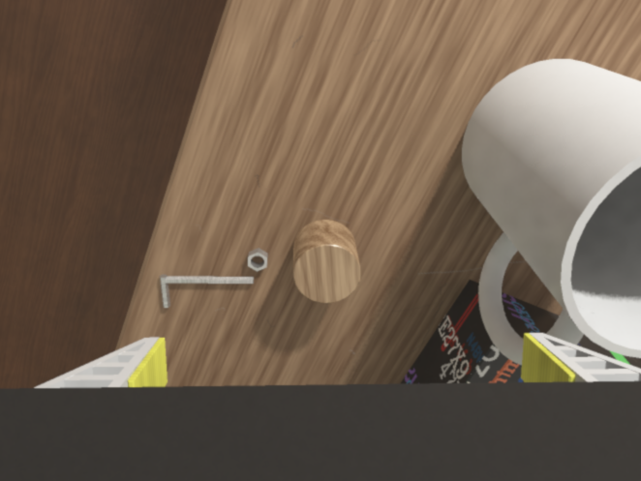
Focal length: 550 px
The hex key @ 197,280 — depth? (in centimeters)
28.3 cm

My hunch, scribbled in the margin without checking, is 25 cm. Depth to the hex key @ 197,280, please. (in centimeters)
28.3 cm

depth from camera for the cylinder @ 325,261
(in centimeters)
25.4 cm

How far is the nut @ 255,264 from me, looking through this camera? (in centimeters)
28.2 cm

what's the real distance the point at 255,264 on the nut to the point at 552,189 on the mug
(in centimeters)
15.4 cm

